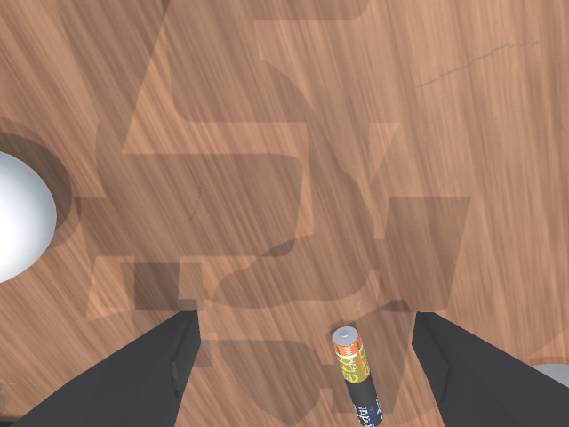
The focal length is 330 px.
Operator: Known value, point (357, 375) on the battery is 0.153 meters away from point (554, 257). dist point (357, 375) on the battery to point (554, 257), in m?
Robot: 0.153 meters.
